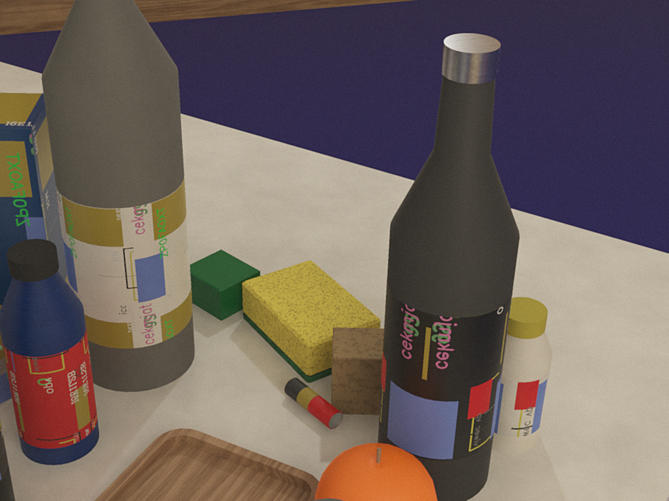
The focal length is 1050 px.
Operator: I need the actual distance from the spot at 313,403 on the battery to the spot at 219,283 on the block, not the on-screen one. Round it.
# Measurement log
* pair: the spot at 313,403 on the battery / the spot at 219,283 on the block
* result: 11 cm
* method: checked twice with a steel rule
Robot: Straight line: 11 cm.
